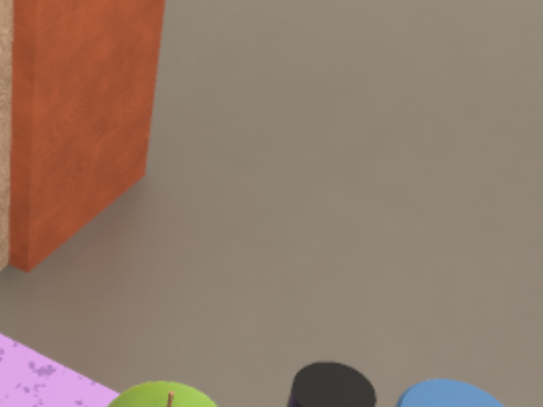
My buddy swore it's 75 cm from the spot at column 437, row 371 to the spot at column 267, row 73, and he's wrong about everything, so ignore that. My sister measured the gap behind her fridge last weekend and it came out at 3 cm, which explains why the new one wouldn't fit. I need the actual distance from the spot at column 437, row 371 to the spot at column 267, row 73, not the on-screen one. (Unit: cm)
Measured in 3D, the distance from the spot at column 437, row 371 to the spot at column 267, row 73 is 93 cm.
